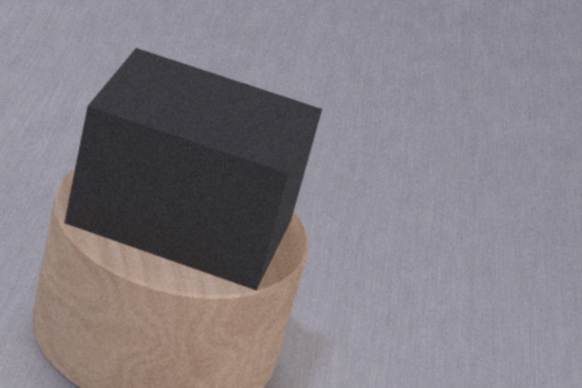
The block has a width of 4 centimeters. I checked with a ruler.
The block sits 26 centimeters from the camera.
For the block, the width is 4 centimeters.
